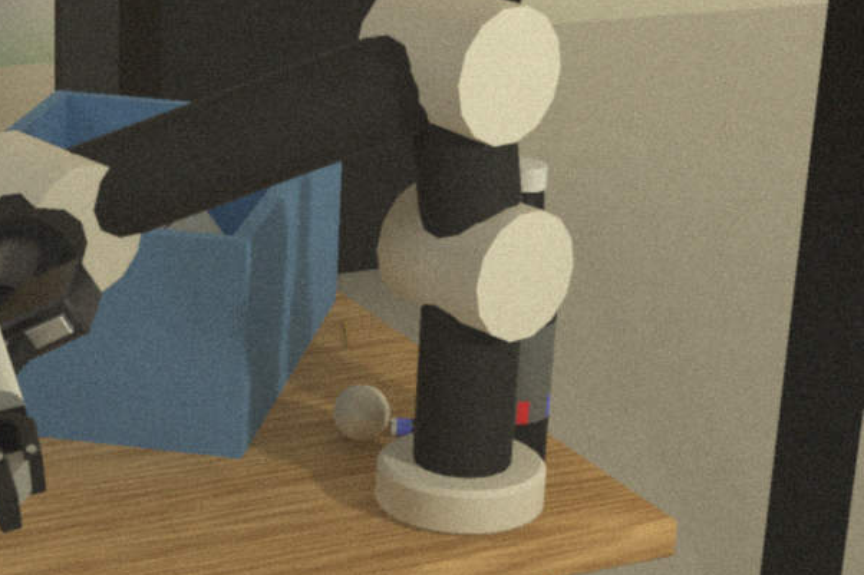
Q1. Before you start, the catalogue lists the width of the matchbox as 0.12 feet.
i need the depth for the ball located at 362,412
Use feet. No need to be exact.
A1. Roughly 6 feet

